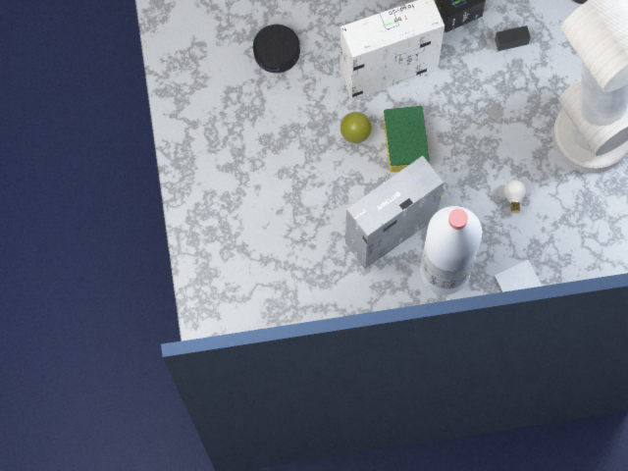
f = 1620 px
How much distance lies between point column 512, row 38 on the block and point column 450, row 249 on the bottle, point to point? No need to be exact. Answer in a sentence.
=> That's roughly 0.5 meters.
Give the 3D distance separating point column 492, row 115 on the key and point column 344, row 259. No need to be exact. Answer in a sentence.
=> That's roughly 0.4 meters.
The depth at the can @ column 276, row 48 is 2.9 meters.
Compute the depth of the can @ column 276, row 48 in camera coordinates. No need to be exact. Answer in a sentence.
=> That's 2.9 meters.
